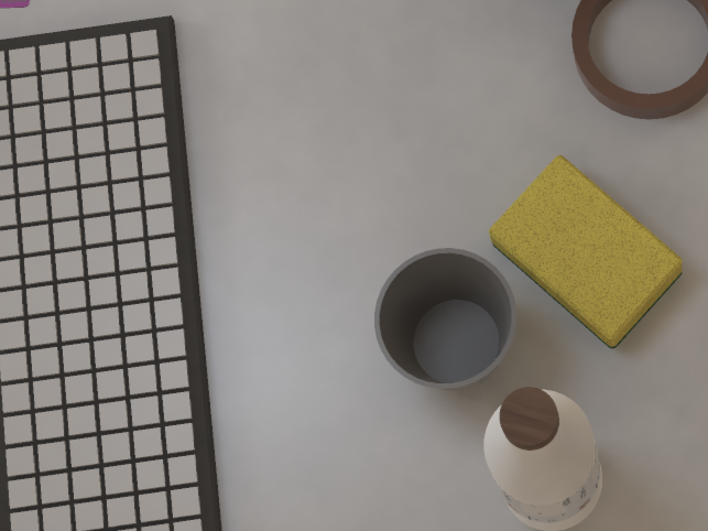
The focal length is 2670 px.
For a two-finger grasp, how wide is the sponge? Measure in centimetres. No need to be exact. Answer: About 7 centimetres
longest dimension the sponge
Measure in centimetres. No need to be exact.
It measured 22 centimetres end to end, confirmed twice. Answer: 22 centimetres
